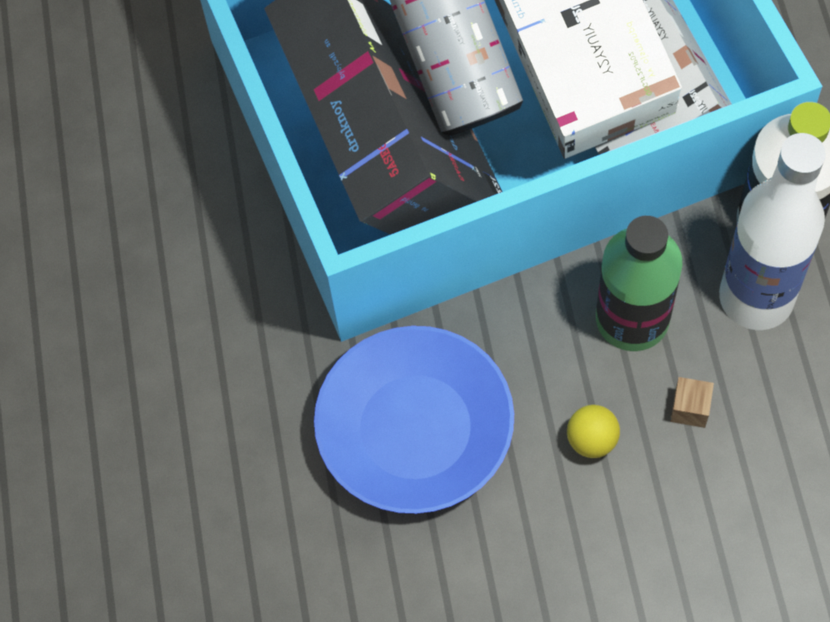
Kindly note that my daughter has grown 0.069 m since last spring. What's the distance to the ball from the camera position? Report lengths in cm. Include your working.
True size ≈ 3.9 cm
Opposite edges: (575, 412), (612, 449)
Size in the image = sqrt((612 - 575)^2 + (449 - 412)^2) = 52 px
Focal length ≈ 1760 px
Depth = focal length * true size / size in the image = 1760 * 3.9 / 52 = 132.0 cm
